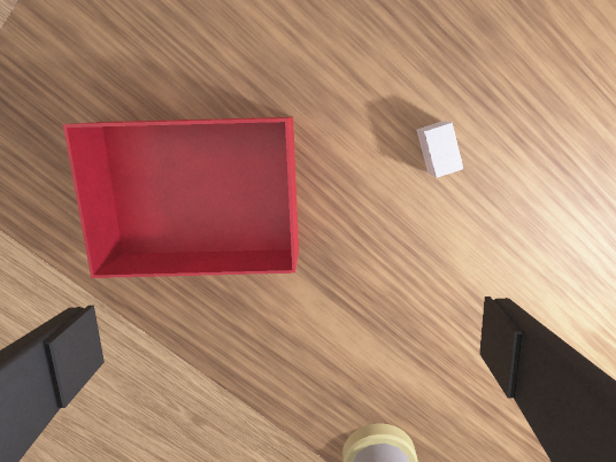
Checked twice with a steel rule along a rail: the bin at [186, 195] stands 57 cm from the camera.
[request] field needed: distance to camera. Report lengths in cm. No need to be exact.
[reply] 57 cm
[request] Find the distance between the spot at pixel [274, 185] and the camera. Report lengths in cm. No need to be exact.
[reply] 56 cm
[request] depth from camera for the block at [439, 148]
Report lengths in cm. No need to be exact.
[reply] 50 cm
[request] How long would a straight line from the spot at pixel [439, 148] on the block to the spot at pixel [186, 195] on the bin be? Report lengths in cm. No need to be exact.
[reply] 34 cm
